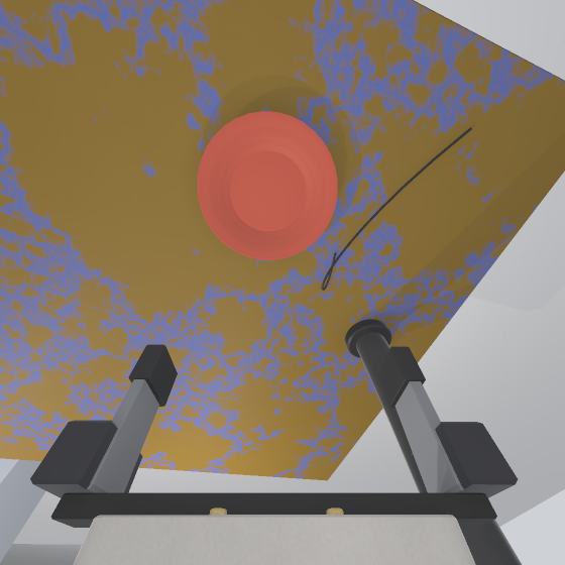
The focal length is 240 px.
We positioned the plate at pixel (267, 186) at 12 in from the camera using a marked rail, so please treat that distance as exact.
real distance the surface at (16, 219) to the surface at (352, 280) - 18 in
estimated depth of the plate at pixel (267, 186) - 12 in
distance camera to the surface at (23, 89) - 10 in
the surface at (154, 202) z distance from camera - 12 in
